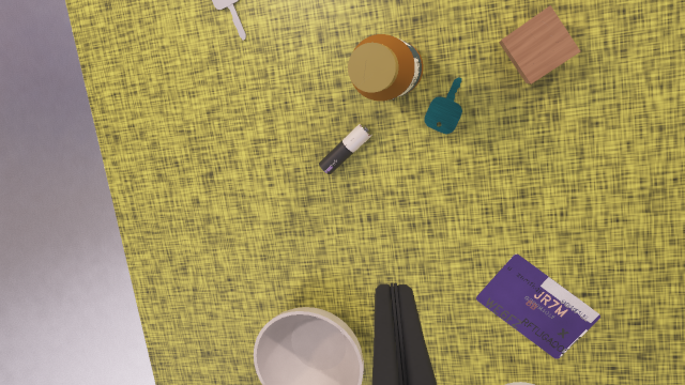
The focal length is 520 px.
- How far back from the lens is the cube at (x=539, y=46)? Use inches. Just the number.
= 14.2
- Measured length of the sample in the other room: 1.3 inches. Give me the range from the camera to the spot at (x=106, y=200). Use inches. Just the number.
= 64.3
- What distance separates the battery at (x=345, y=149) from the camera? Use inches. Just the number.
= 17.1
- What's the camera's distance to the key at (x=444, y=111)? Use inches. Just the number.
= 16.5
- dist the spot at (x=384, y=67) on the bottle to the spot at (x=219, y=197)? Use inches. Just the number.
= 9.2
